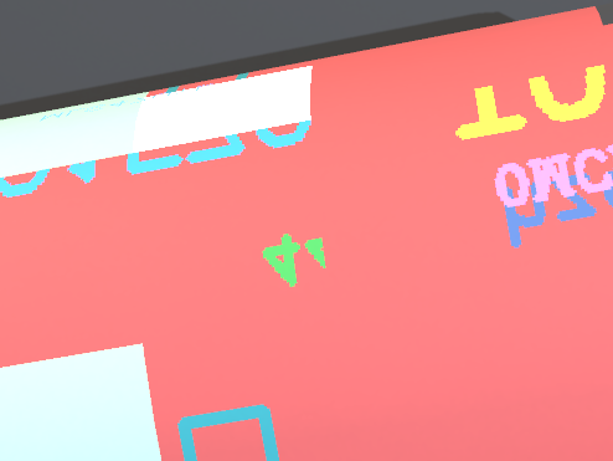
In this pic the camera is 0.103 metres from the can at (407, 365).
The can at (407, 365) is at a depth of 0.103 metres.
